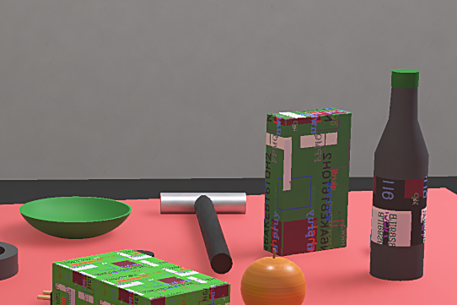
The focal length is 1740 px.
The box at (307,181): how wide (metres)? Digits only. 0.1
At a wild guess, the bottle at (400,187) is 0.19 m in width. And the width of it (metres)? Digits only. 0.06
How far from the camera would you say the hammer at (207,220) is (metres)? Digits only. 2.11
